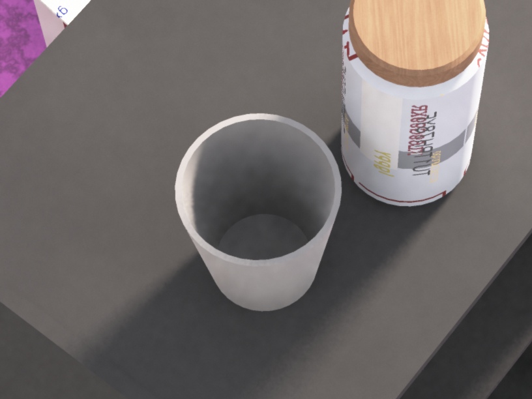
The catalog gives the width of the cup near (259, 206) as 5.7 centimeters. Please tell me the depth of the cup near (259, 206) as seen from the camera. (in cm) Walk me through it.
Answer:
Physical span = 5.7 cm (your figure)
Opposite edges: (176, 181), (329, 235)
Span in pixels = √((329 − 176)² + (235 − 181)²) = 162 px
Focal length ≈ 2040 px
Distance from the camera = focal length × physical span ÷ span in pixels = 2040 × 5.7 ÷ 162 = 71.8 cm
